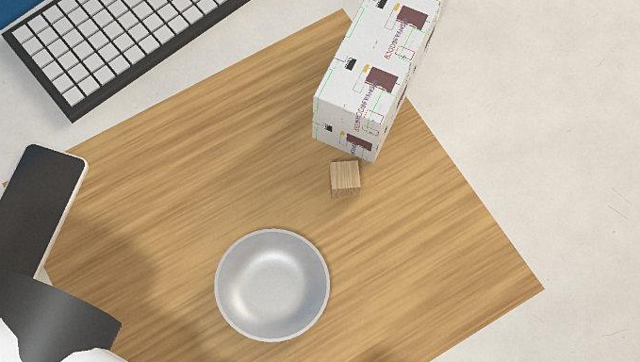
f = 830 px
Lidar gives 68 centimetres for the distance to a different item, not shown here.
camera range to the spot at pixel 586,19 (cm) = 91
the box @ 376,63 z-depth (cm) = 78
